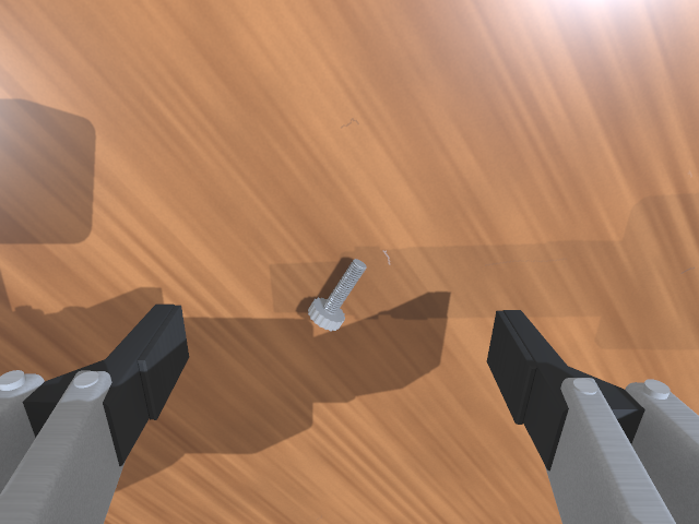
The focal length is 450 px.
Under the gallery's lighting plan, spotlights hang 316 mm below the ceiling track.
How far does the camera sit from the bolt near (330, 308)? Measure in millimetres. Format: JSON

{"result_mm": 143}

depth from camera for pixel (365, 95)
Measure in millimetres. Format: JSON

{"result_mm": 122}

